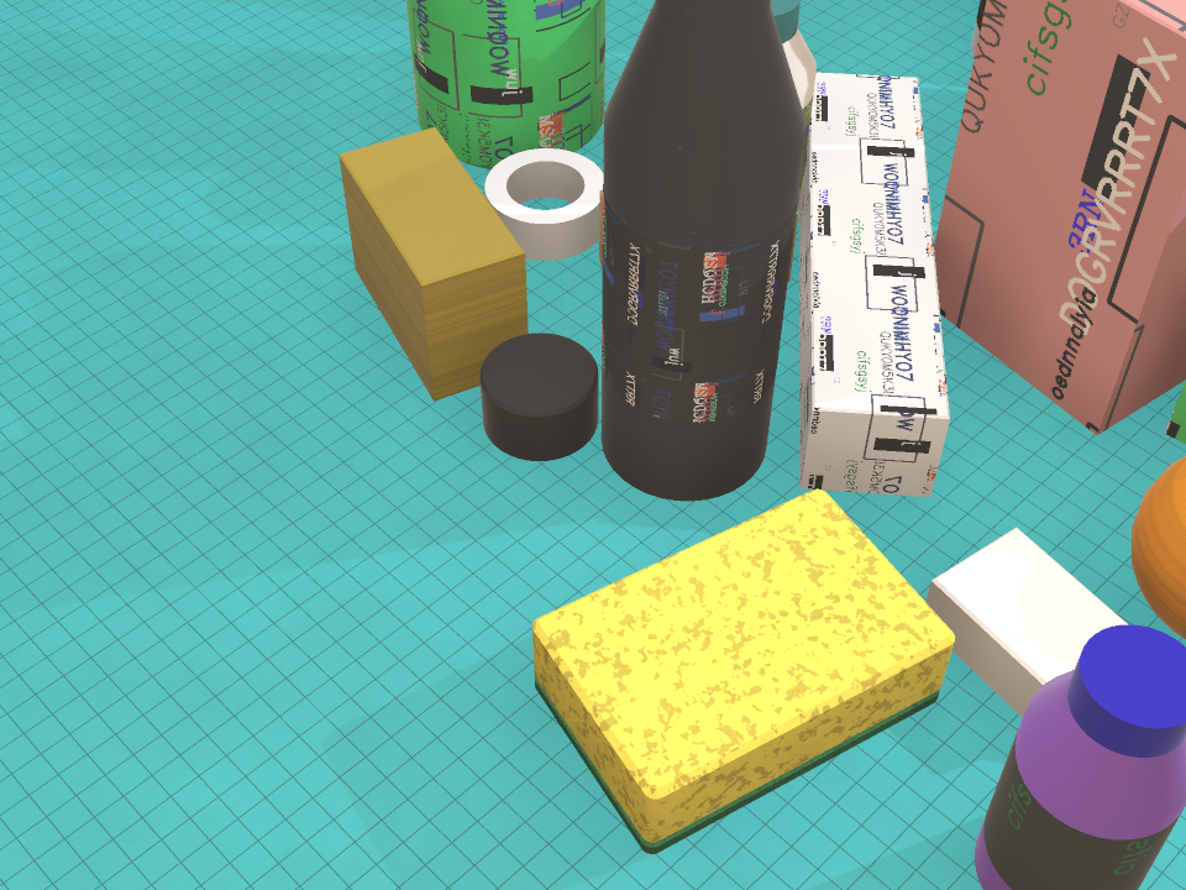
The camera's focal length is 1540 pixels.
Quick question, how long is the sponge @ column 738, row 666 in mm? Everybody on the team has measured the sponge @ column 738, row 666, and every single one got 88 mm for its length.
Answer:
88 mm
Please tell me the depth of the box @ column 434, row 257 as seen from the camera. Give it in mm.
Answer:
approximately 422 mm
